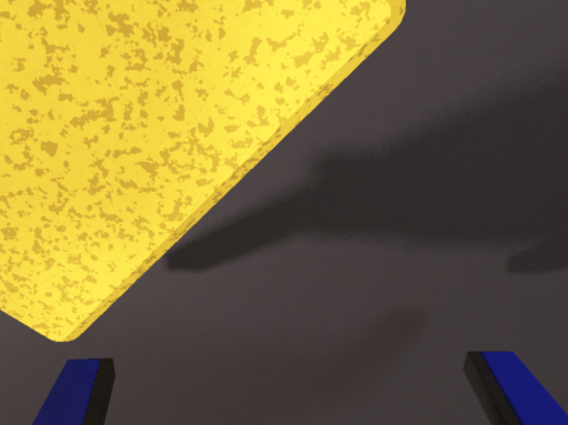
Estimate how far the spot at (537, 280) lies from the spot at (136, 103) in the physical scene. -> 104 millimeters.
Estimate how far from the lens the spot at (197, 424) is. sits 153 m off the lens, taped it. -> 153 m can't be right. It looks like about 153 millimeters.
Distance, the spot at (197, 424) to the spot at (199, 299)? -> 44 millimeters.
